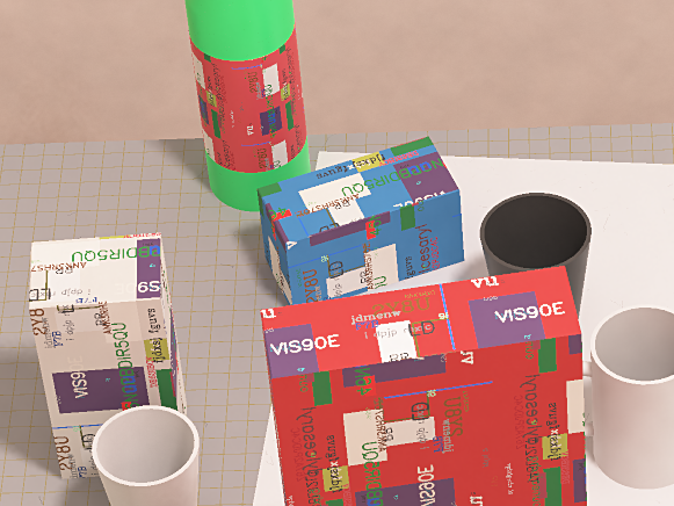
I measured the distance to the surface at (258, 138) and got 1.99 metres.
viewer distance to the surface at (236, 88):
1.96 metres.
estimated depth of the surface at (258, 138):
1.99 metres.
